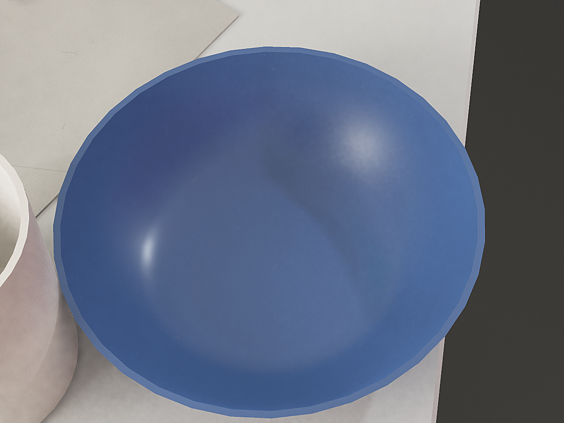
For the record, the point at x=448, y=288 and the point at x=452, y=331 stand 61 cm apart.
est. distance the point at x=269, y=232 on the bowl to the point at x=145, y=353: 8 cm
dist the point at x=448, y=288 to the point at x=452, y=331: 61 cm
